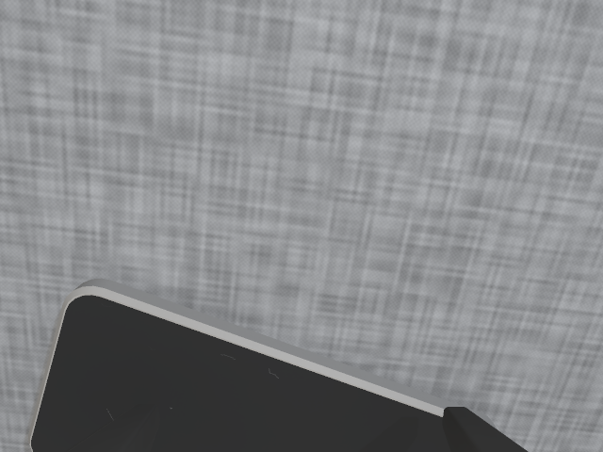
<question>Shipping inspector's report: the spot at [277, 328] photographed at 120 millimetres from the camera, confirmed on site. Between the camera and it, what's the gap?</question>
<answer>From what you told me, 120 millimetres.</answer>
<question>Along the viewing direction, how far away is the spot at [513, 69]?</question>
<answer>It's 98 millimetres away.</answer>
